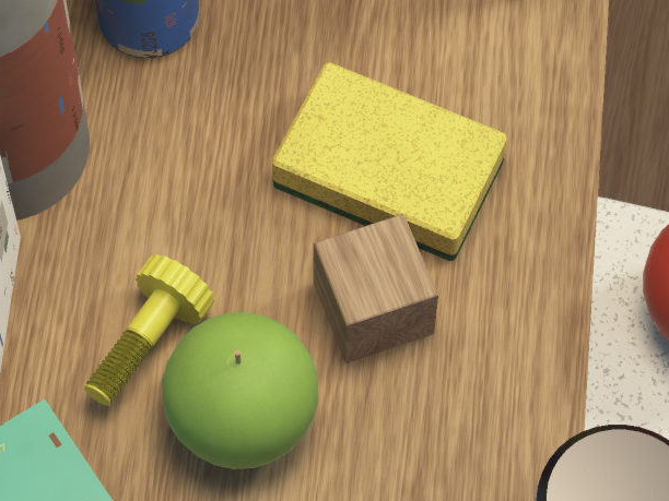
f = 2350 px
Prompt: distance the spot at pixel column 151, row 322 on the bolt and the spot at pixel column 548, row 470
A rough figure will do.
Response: 0.22m

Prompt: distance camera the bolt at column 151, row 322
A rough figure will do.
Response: 1.13m

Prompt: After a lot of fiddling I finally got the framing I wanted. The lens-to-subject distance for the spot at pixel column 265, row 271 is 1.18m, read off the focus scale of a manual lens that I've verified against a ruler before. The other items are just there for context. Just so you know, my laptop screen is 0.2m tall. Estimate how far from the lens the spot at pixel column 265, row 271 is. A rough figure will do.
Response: 1.18m

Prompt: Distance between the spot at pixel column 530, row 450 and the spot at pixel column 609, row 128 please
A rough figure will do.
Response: 0.9m

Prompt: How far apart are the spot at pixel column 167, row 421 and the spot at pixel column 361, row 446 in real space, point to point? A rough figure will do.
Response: 0.09m

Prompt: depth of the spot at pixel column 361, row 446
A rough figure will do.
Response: 1.14m

